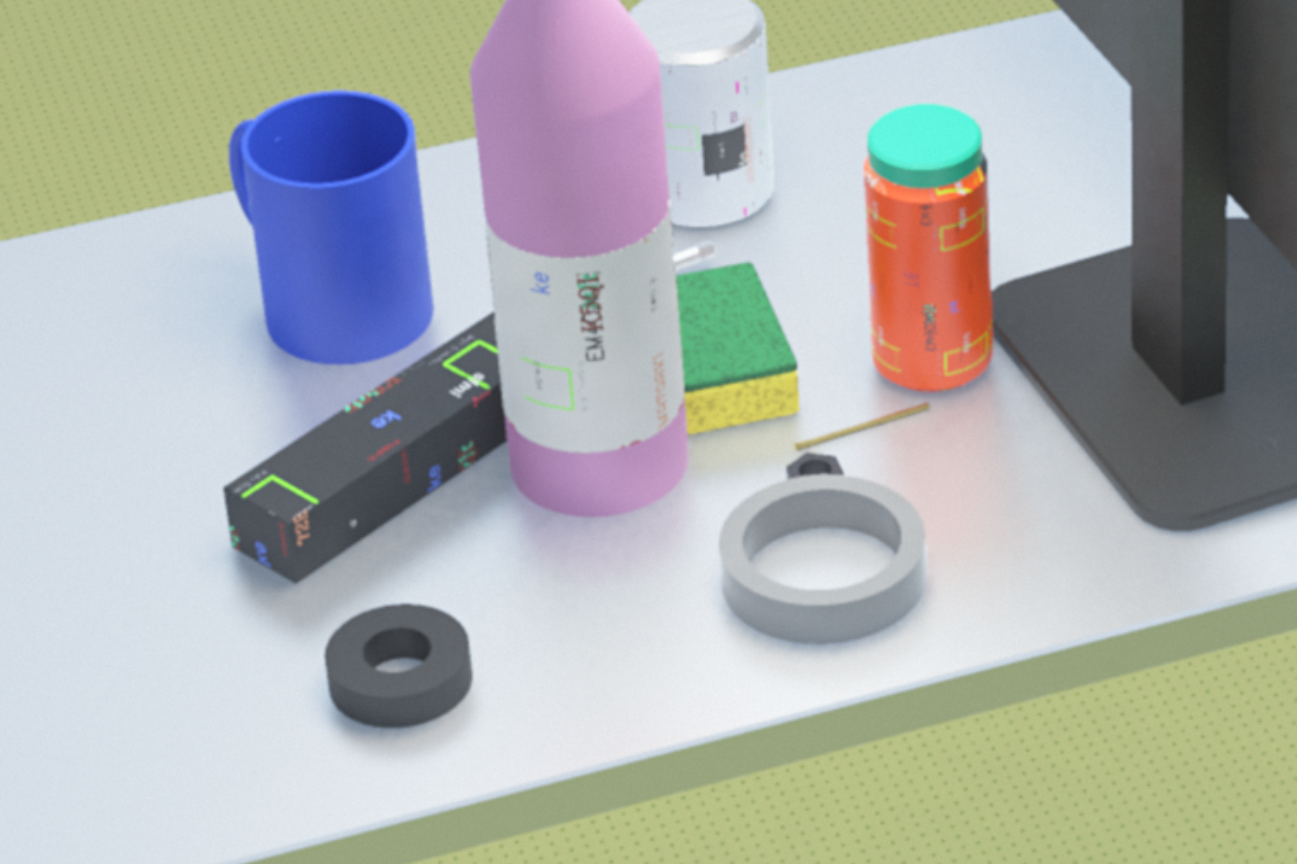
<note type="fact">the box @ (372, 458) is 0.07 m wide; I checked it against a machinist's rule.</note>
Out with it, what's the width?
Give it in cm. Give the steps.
True size = 7.0 cm (from the question)
Answer: 7.0 cm
